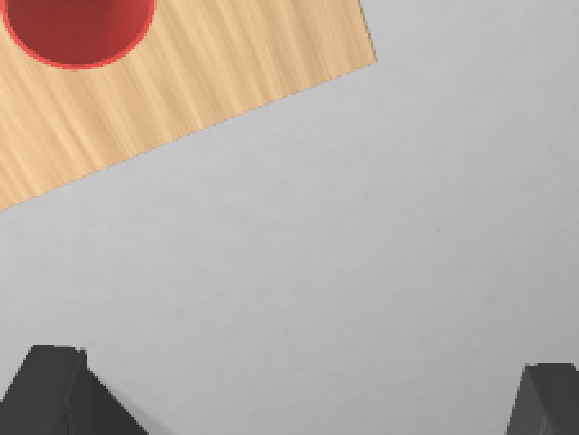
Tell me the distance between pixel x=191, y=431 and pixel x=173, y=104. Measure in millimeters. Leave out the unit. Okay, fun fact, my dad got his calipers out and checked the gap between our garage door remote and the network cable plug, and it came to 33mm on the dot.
1874
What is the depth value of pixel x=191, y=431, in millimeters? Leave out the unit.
2238
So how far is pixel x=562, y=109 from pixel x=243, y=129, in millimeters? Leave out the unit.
735
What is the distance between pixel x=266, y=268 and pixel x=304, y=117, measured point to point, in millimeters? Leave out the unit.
432
